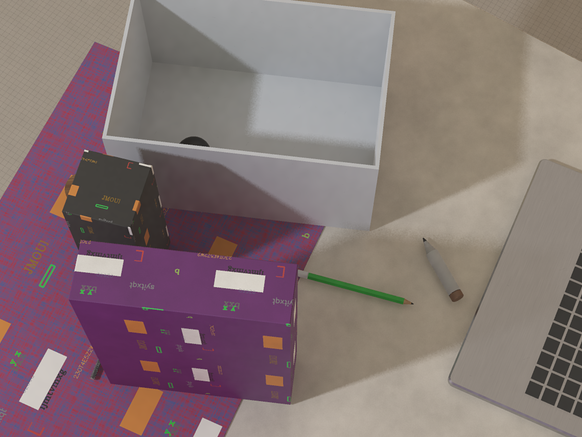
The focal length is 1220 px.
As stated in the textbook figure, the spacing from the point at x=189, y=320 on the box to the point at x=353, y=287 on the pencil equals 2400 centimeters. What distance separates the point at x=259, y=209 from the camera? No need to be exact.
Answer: 144 centimeters
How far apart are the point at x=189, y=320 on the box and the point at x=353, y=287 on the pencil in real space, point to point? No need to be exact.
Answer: That 2400 centimeters doesn't fit this picture. I'd estimate 33 centimeters.
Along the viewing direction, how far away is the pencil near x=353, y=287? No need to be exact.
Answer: 142 centimeters
